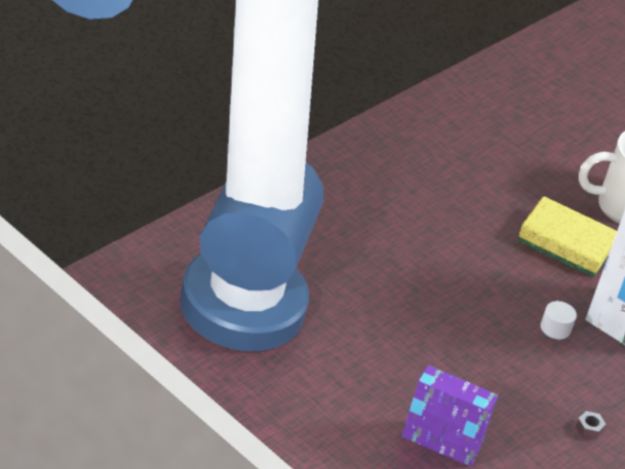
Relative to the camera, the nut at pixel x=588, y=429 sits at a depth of 2.55 metres.
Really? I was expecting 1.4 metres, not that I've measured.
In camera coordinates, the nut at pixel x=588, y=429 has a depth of 2.55 metres.
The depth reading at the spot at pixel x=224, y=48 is 4.36 metres.
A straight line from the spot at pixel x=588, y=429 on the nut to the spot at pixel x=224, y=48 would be 1.94 metres long.
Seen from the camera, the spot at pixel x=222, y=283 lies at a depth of 2.55 metres.
